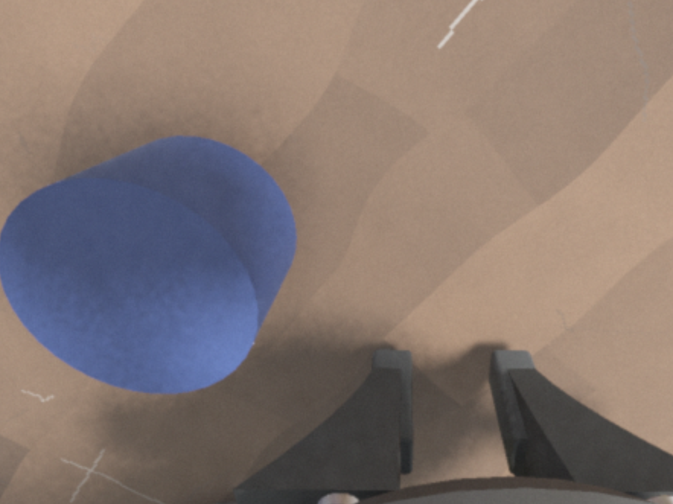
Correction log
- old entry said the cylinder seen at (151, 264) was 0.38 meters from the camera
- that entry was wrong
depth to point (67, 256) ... 0.07 meters
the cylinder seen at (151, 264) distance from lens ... 0.07 meters
